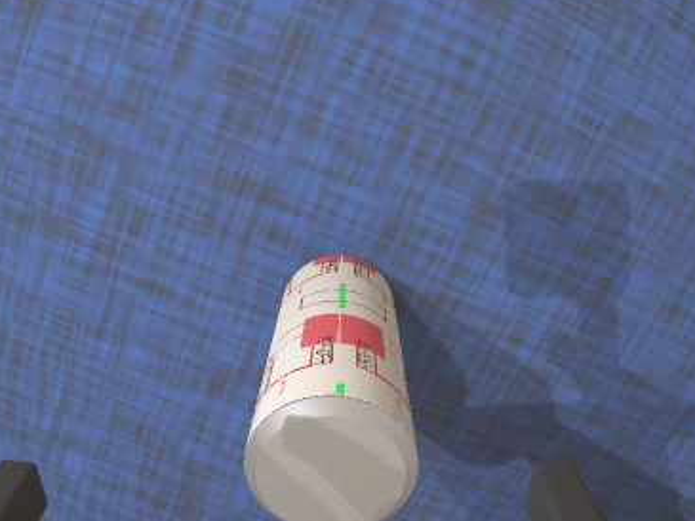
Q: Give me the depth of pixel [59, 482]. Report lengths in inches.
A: 13.8 inches
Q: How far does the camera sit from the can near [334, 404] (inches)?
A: 7.1 inches
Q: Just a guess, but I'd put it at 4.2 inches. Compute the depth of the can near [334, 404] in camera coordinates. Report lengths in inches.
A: 7.1 inches
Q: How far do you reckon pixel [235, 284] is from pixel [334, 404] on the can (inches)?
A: 5.6 inches
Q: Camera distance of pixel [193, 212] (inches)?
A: 11.7 inches
